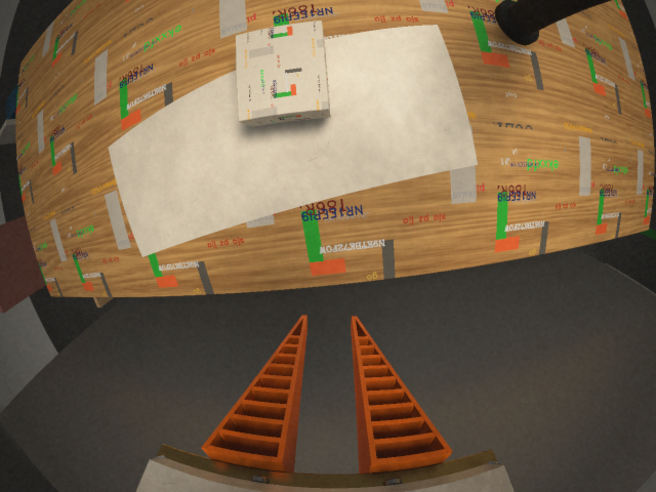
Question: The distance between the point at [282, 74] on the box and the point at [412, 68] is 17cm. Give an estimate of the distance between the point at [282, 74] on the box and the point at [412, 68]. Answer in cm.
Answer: 17cm.

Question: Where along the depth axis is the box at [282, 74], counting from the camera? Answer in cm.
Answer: 23.3cm.

